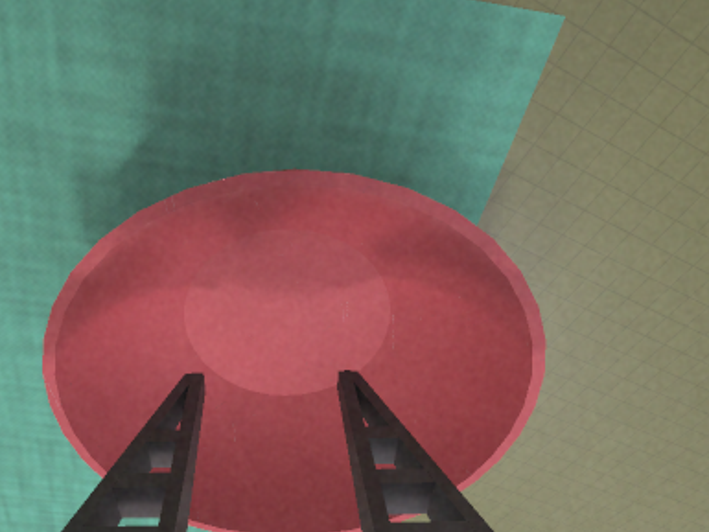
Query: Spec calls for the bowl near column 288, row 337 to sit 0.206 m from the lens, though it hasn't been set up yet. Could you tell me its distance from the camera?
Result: I'd say 0.153 m.
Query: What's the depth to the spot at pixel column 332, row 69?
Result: Estimated at 0.117 m.
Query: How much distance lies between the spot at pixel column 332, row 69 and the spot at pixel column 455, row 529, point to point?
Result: roughly 0.104 m
